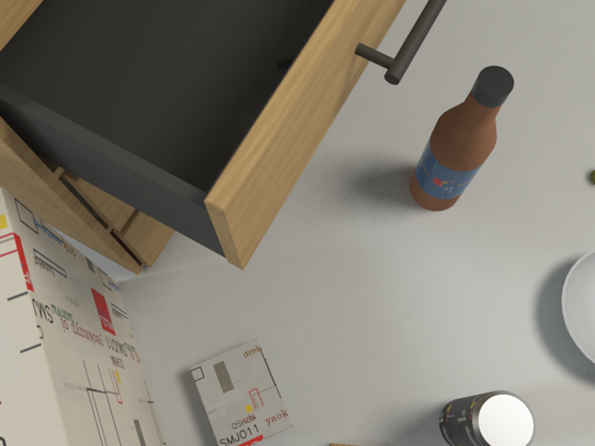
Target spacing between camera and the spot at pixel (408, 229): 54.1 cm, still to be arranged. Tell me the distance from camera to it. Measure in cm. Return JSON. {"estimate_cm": 70.2}
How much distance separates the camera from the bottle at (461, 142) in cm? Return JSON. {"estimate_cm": 56.3}
